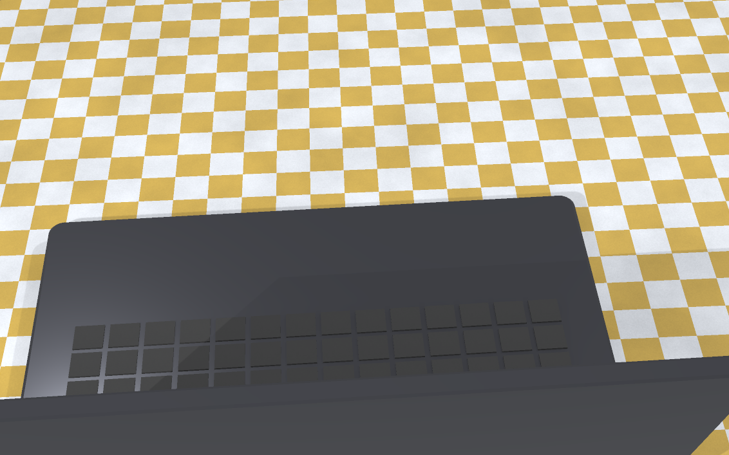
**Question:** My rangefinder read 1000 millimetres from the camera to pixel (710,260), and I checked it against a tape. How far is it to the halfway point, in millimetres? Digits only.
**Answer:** 500

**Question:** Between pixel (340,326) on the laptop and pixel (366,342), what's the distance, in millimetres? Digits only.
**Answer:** 25

